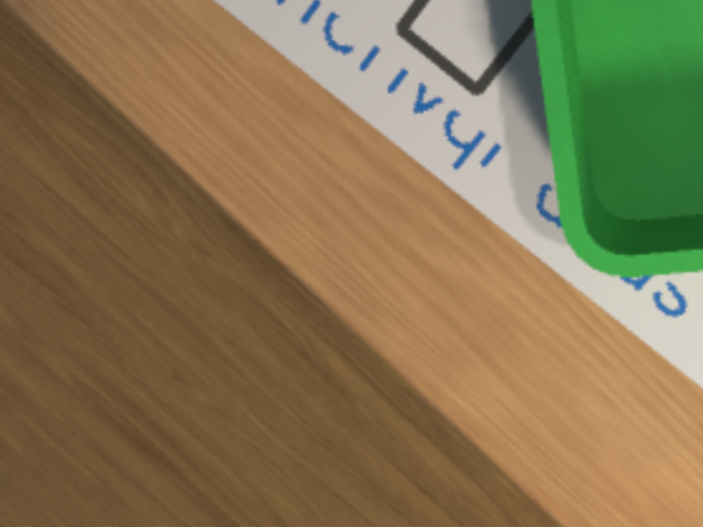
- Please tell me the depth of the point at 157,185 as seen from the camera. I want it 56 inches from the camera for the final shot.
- 48.1 inches
